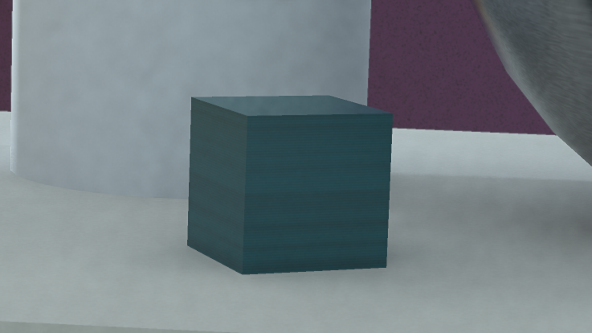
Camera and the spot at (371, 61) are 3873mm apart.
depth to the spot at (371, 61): 3873mm
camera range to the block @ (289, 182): 325mm
